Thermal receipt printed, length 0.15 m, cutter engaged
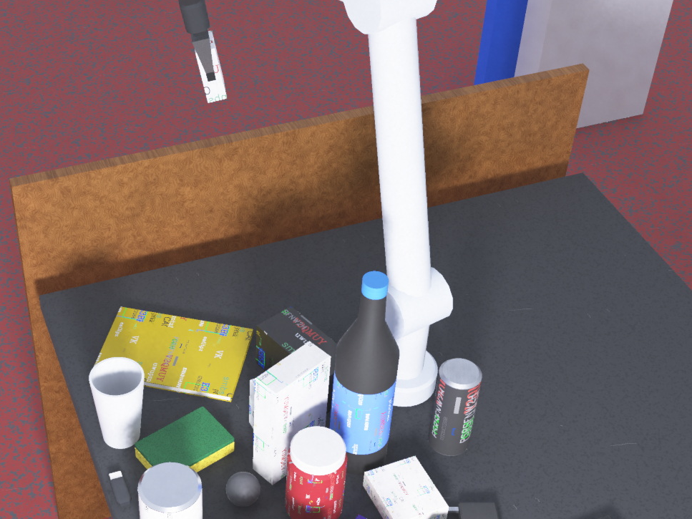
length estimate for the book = 0.2 m.
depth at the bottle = 1.47 m.
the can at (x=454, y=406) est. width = 0.05 m.
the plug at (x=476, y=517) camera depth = 1.52 m.
